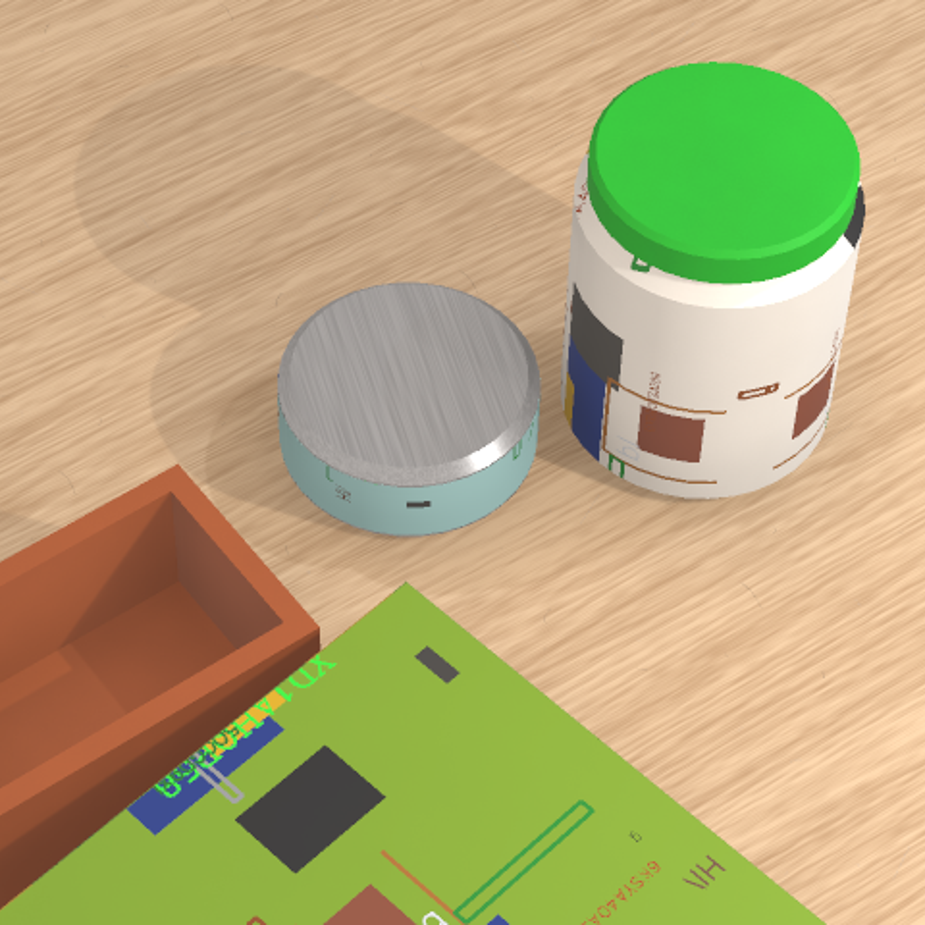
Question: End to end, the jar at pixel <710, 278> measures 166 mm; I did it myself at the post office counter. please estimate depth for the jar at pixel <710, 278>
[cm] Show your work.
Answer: Real span: about 16.6 cm (given)
Endpoints: (692, 495), (732, 64)
Span in pixels = sqrt((732 - 692)^2 + (495 - 64)^2) = 433 px
Focal length: about 3100 px
Distance = focal length * real span / span in pixels = 3100 * 16.6 / 433 = 118.8 cm
